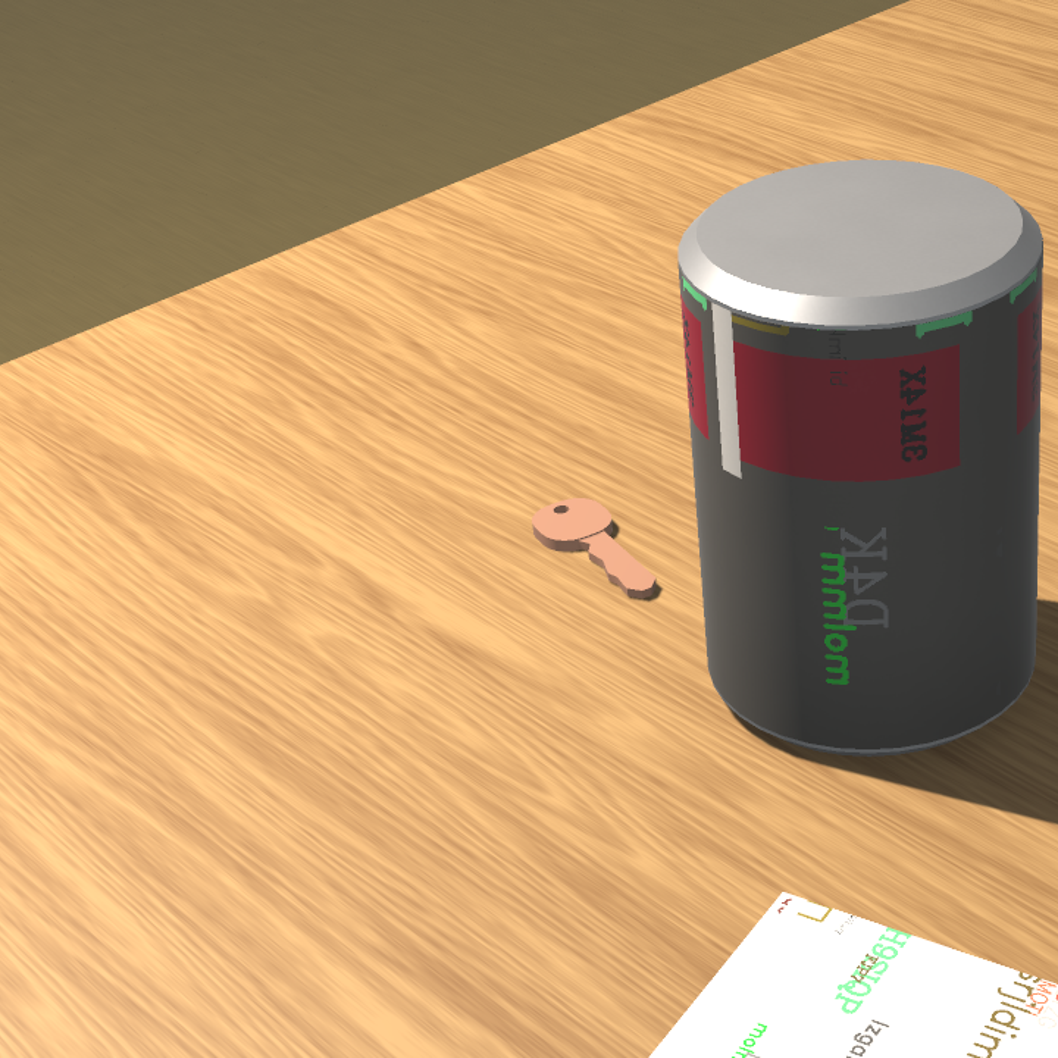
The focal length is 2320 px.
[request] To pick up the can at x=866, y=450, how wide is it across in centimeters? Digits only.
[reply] 7.1
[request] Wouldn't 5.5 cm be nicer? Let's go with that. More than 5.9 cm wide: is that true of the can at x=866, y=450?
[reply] Yes
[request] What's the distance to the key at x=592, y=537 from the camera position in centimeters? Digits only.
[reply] 57.7
